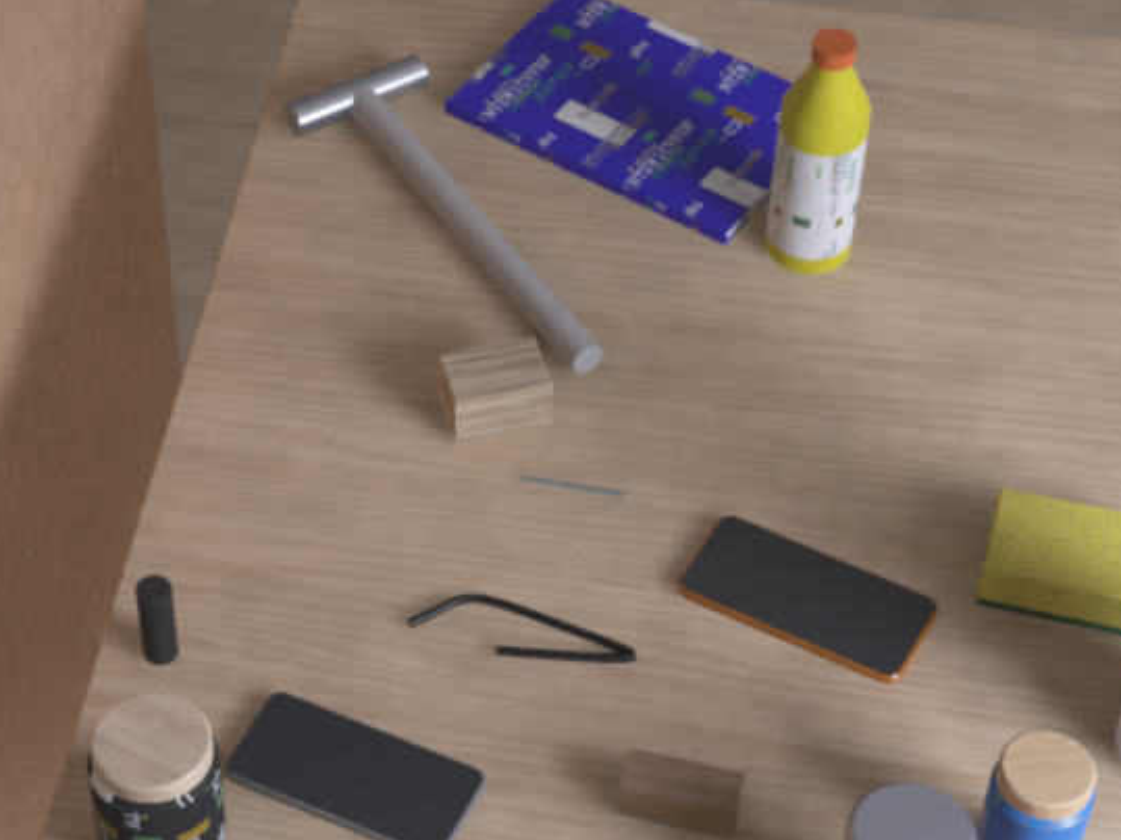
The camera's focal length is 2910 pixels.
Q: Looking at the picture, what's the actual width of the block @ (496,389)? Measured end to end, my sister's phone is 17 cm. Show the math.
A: Distance from the camera ≈ 195.7 cm
Edges: (442, 400), (550, 378)
Span in the image = sqrt((550 - 442)^2 + (400 - 378)^2) = 110 px
Physical span = distance from the camera * span in the image / focal length = 195.7 * 110 / 2910 = 7.4 cm
